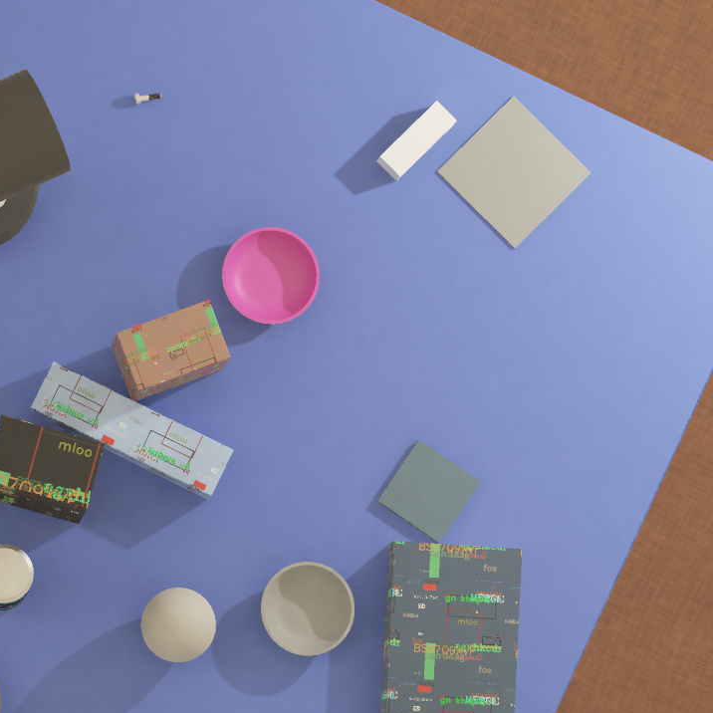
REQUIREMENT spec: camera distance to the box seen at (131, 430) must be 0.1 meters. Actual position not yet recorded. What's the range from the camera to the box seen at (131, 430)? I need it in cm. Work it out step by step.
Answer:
Physical size ≈ 5.2 cm
Endpoints: (118, 456), (143, 405)
Size in pixels = √((143 − 118)² + (456 − 405)²) = 57 px
Focal length ≈ 3790 px
Depth = focal length × physical size / size in pixels = 3790 × 5.2 / 57 = 345.8 cm
